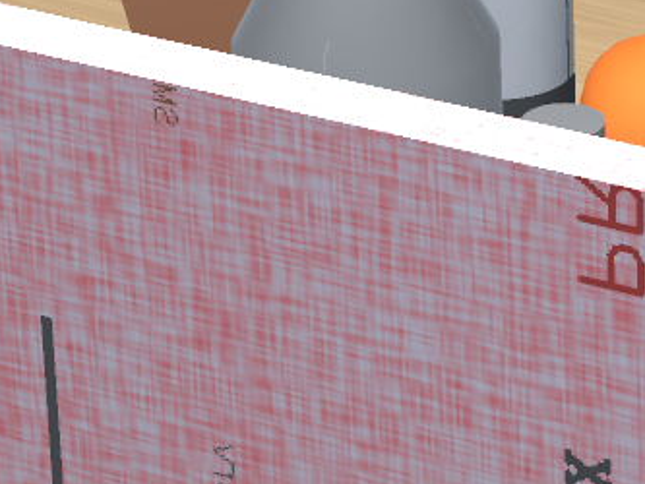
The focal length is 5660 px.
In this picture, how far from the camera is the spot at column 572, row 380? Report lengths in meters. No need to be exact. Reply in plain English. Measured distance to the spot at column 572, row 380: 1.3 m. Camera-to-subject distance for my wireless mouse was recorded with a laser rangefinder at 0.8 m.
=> The camera depth at the spot at column 572, row 380 is 1.3 m.
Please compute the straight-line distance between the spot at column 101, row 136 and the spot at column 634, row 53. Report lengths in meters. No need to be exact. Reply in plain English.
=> The segment joining the spot at column 101, row 136 and the spot at column 634, row 53 has a length of 0.9 m.
